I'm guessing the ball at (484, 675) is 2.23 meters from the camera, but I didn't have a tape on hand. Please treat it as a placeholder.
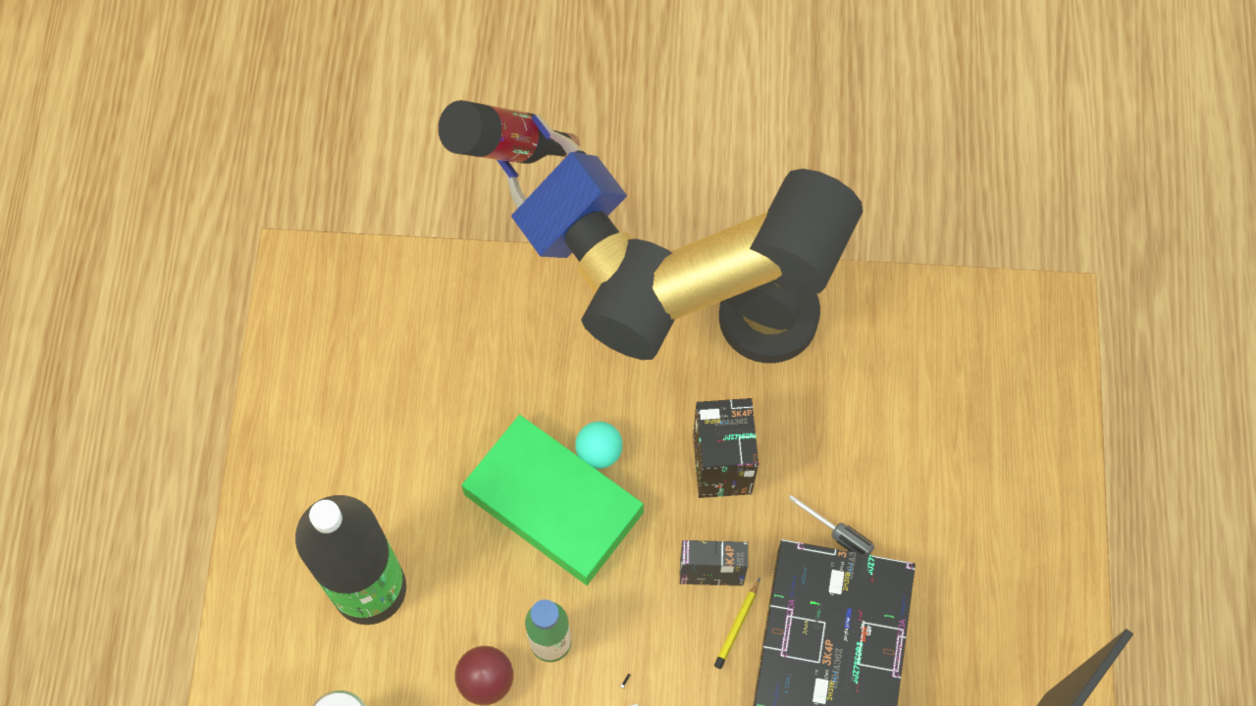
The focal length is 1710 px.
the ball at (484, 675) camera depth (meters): 1.9
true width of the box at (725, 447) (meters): 0.07
